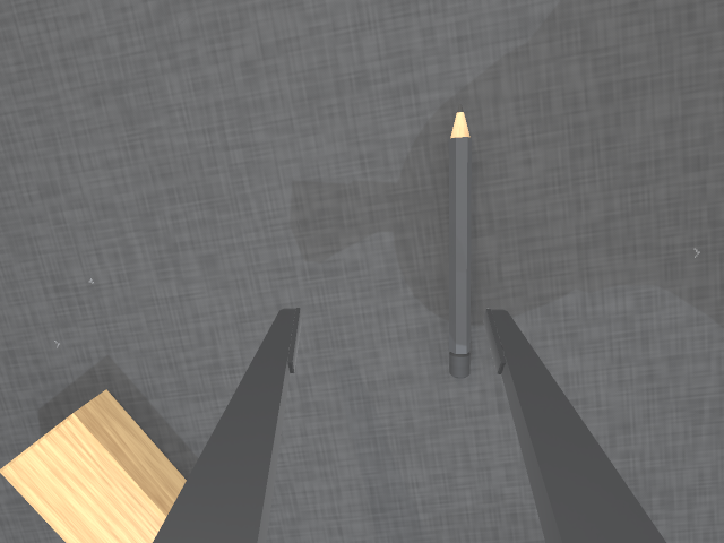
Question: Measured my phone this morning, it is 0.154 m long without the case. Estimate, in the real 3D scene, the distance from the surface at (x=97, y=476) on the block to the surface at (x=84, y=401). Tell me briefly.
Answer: Estimated: 0.034 m.

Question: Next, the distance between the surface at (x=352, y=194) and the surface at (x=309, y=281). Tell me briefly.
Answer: The distance is about 0.036 m.

